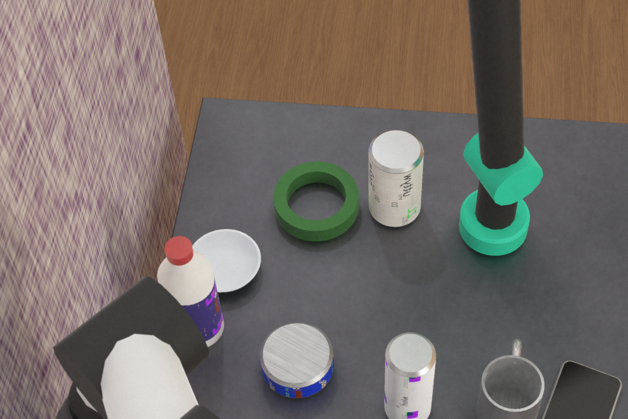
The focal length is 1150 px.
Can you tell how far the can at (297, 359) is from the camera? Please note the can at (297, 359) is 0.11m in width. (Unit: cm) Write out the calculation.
Physical size = 11.0 cm (given)
Endpoints: (260, 362), (333, 357)
Size in pixels = √((333 - 260)² + (362 - 357)²) = 73 px
Distance from the camera = focal length × physical size / size in pixels = 1150 × 11.0 / 73 = 173.3 cm
